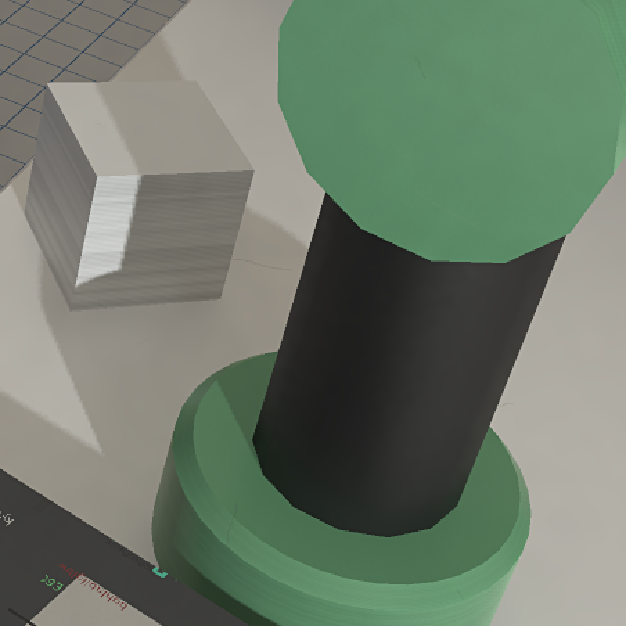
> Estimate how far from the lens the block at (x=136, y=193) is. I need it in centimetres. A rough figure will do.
45
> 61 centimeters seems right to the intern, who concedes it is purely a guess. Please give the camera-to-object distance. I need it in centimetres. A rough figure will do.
45
